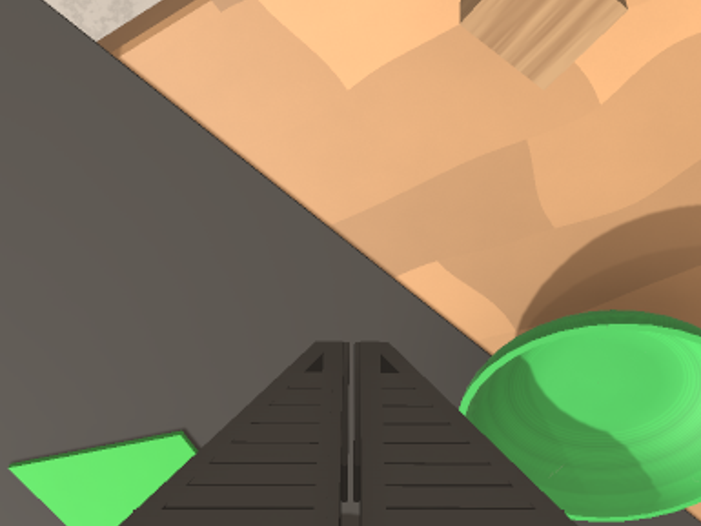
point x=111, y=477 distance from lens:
43.2 cm
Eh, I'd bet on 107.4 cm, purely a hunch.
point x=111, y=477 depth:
43.2 cm
